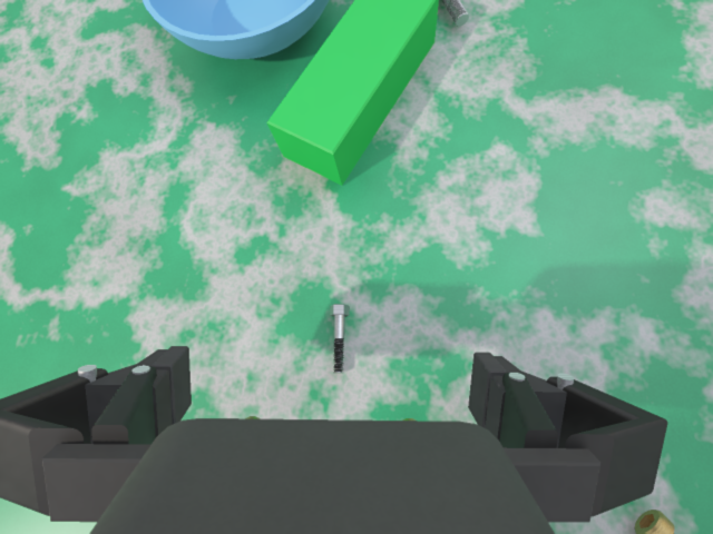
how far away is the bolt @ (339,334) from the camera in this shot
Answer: 0.187 meters
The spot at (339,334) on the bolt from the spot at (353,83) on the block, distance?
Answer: 0.116 meters
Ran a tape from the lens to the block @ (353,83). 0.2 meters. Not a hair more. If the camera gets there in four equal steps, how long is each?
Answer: 0.05 meters
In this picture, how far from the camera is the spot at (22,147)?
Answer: 0.25 meters
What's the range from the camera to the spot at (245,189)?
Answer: 0.226 meters
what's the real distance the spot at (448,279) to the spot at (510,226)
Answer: 0.041 meters
